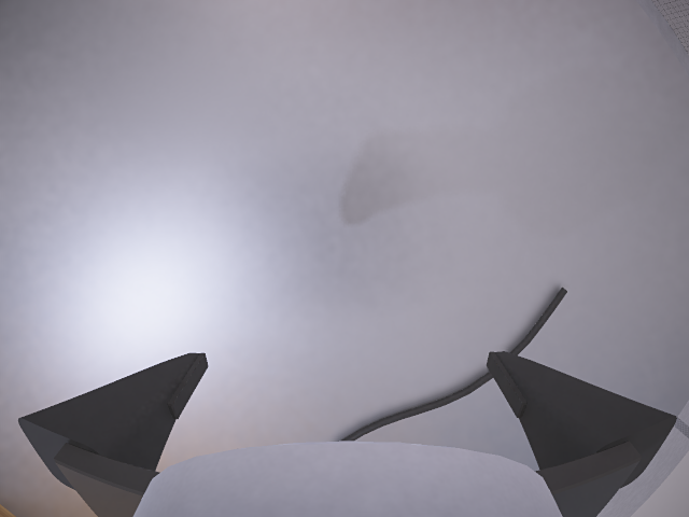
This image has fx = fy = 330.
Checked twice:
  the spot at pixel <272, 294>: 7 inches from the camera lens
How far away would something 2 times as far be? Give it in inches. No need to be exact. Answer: 14 inches.
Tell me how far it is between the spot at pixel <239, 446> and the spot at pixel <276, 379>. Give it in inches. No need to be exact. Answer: 3 inches.
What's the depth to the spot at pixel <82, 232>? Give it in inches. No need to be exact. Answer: 6 inches.
